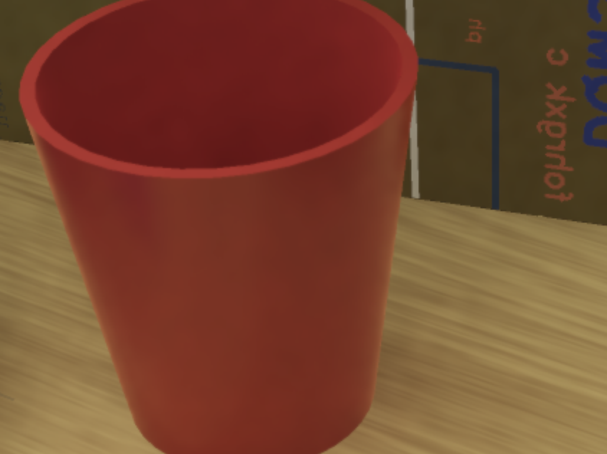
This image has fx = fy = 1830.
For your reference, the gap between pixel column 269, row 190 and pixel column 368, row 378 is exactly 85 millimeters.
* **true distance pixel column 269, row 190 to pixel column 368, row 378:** 85 millimeters.
